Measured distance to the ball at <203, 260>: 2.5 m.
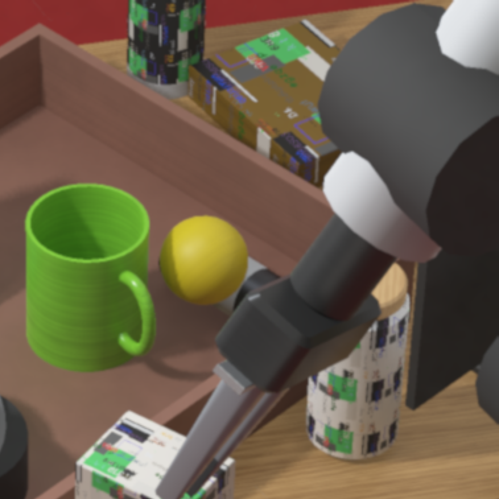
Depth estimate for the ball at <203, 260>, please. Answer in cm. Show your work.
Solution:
Distance = 250.0 cm (given)
No estimate is needed, so the answer is 250.0 cm.
